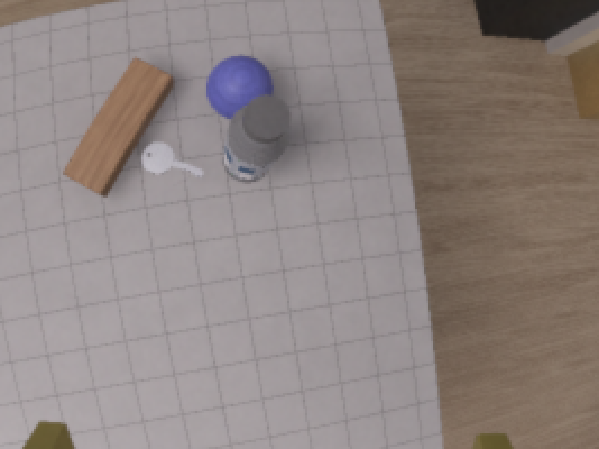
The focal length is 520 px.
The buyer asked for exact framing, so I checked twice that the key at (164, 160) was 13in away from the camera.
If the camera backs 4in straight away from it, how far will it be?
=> 17in.
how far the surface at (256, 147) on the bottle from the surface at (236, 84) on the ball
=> Around 2.5in.
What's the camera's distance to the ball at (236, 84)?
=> Around 11.9in.
